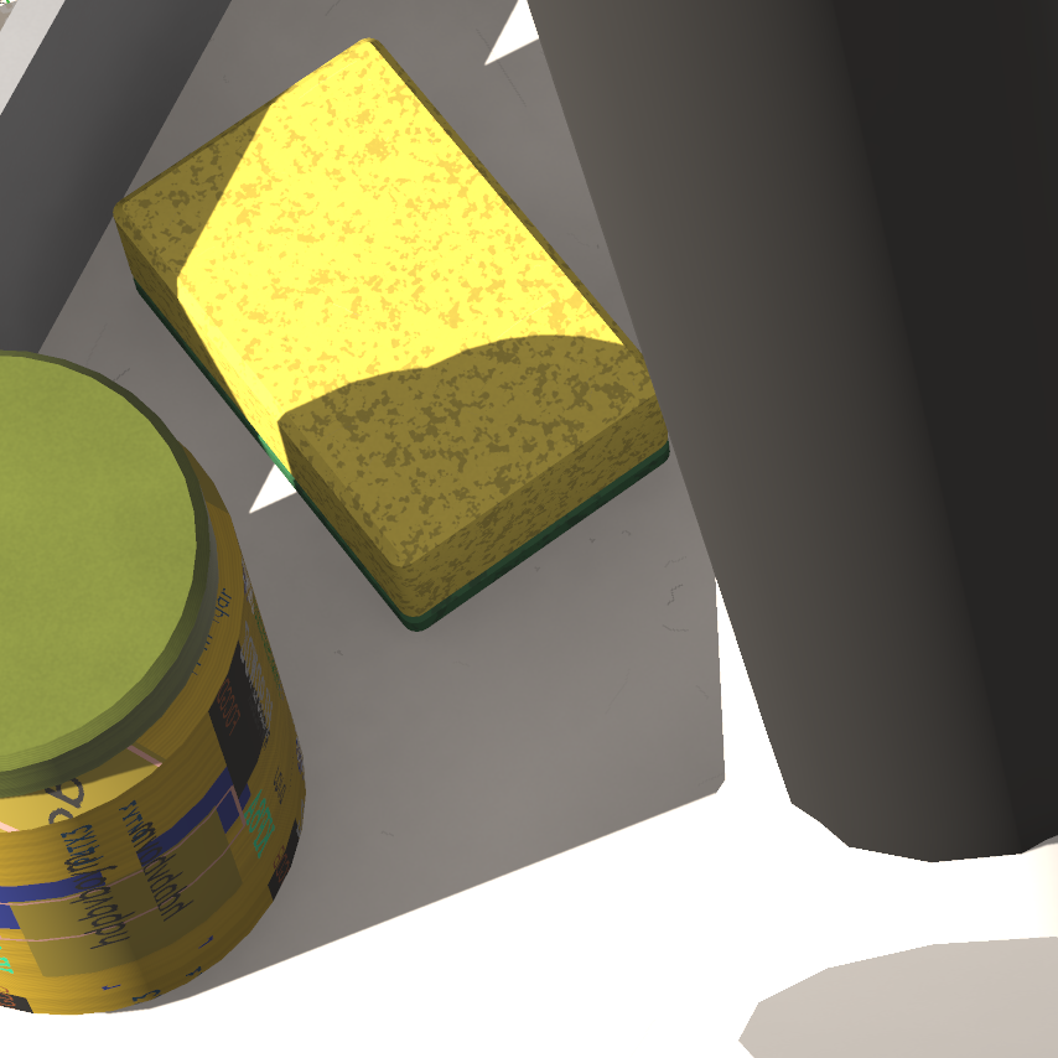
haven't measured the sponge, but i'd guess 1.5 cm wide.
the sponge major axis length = 9.7 cm.
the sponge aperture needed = 6.5 cm.
